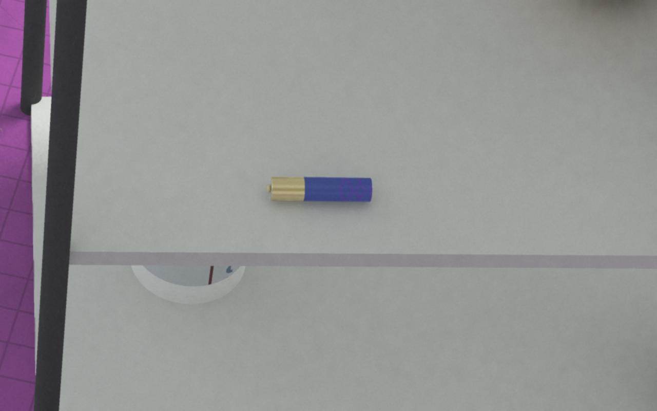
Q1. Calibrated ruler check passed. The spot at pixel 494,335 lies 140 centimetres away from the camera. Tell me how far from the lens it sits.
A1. 140 centimetres

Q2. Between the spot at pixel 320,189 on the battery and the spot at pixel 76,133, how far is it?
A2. ~12.9 centimetres

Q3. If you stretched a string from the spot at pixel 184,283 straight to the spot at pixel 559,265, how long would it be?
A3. ~26.7 centimetres

